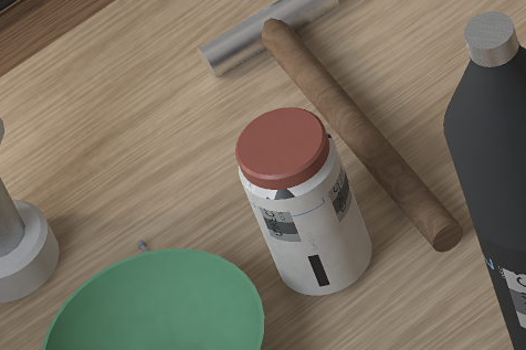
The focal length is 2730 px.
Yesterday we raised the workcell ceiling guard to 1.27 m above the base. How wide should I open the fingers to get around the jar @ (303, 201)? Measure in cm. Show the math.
Depth ≈ 184.5 cm
Endpoints: (257, 218), (349, 184)
Apparent size = √((349 − 257)² + (218 − 184)²) = 98 px
True size = depth × apparent size / focal length = 184.5 × 98 / 2730 = 6.6 cm
